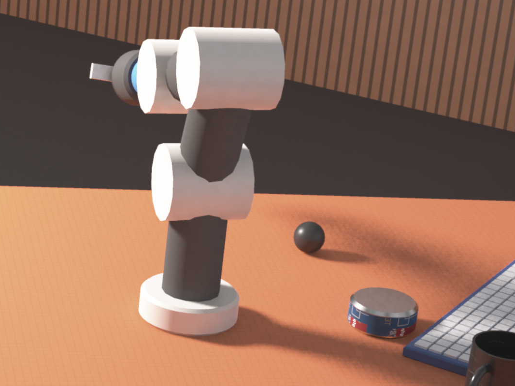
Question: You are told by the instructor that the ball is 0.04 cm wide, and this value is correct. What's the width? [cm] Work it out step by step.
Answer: 0.04 cm can't be right, so I'll go by the picture.
Distance ≈ 240.9 cm
Endpoints: (293, 237), (324, 237)
Size in the image = 324 - 293 = 31 px
Focal length ≈ 1810 px
Actual size = distance · size in the image / focal length = 240.9 · 31 / 1810 = 4.1 cm
